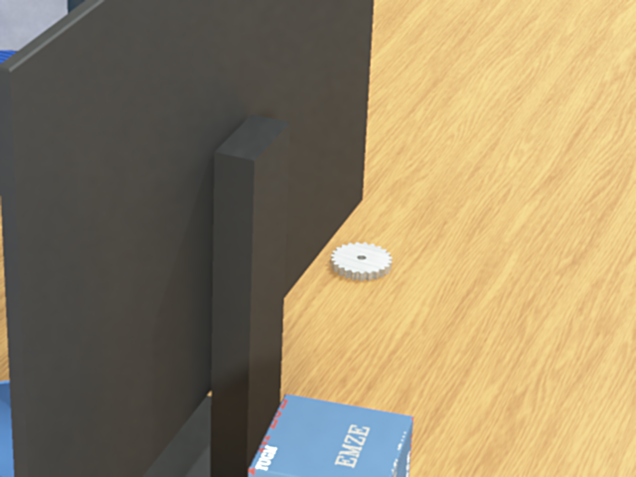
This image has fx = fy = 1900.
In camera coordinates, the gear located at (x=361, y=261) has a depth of 153 centimetres.
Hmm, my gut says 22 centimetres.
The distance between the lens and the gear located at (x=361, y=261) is 153 centimetres.
